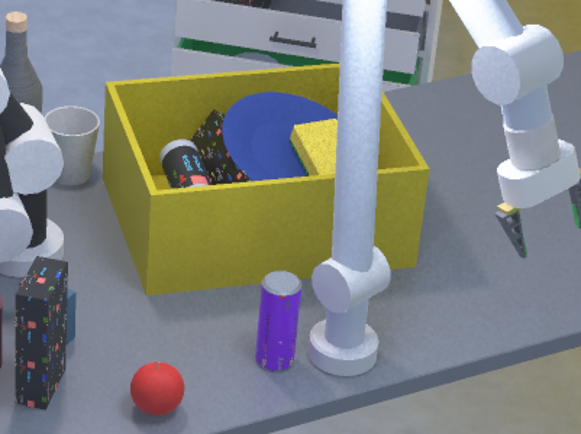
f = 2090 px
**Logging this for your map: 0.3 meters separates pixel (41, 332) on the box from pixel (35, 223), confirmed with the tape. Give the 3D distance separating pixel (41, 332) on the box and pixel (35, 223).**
0.3 meters

